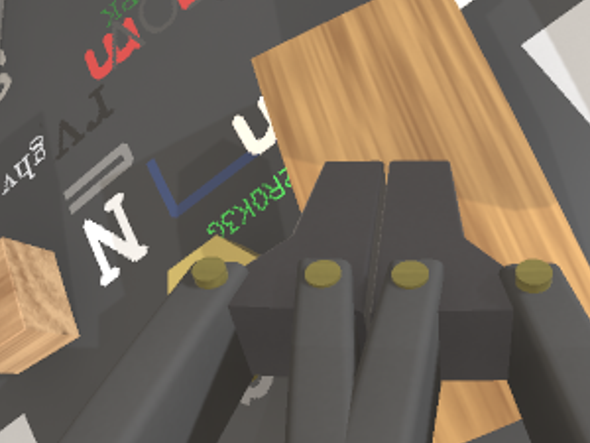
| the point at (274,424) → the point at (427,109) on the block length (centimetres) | 7.9 |
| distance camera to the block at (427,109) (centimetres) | 12 |
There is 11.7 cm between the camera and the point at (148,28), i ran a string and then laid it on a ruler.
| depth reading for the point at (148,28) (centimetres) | 11.7 |
